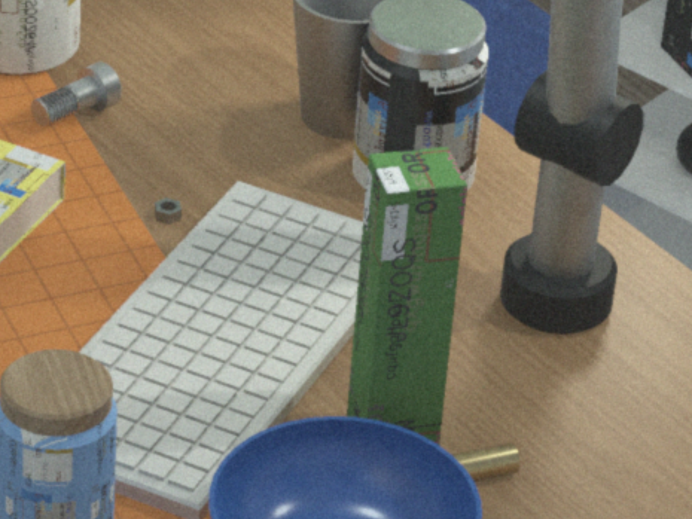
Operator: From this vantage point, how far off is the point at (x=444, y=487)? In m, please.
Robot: ~1.78 metres
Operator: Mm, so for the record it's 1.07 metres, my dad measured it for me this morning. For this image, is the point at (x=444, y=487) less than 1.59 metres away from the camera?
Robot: yes
